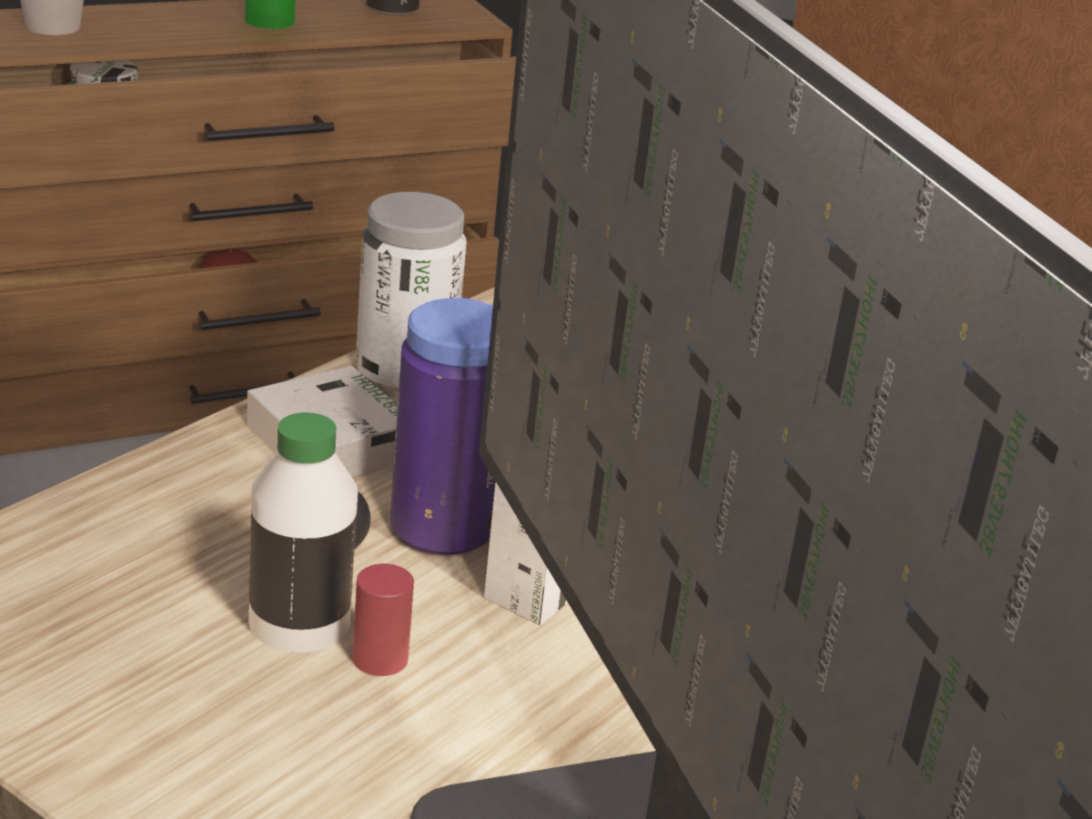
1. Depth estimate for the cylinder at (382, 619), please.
94.1 centimetres.
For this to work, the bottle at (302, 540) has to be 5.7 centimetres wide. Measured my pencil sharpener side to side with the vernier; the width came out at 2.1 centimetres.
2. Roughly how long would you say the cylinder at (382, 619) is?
6 centimetres.
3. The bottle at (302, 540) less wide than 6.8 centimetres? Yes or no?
Yes.
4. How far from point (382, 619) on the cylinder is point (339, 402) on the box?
24.3 centimetres.
